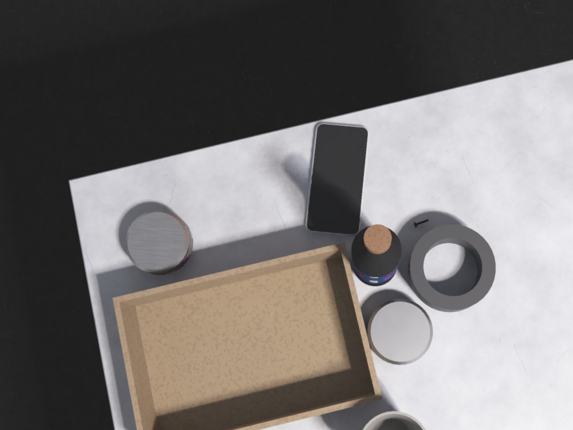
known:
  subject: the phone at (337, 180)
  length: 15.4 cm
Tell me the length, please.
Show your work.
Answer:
Real size ≈ 15.4 cm (your figure)
So the length is 15.4 cm.
